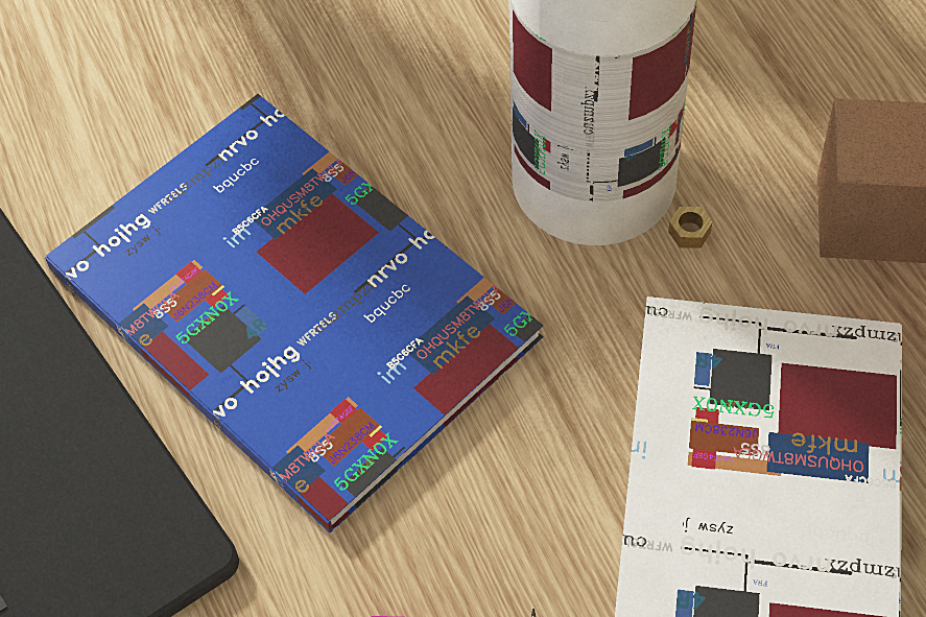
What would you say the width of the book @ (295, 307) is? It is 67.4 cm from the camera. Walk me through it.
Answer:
Depth ≈ 67.4 cm (given)
Edge pixels: (193, 403), (386, 198)
Apparent span = √((386 - 193)² + (403 - 198)²) = 282 px
Focal length ≈ 1790 px
Actual span = depth × apparent span / focal length = 67.4 × 282 / 1790 = 10.6 cm
